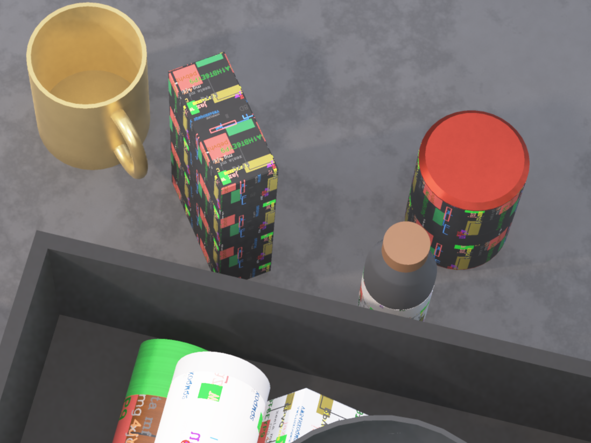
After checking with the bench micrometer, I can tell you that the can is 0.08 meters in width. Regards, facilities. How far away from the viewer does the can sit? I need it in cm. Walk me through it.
Real span ~ 8.0 cm (from the question)
Edges: (413, 174), (517, 205)
Span in the image = sqrt((517 - 413)**2 + (205 - 174)**2) = 109 px
Focal length ~ 2020 px
Distance = focal length * real span / span in the image = 2020 * 8.0 / 109 = 148.3 cm
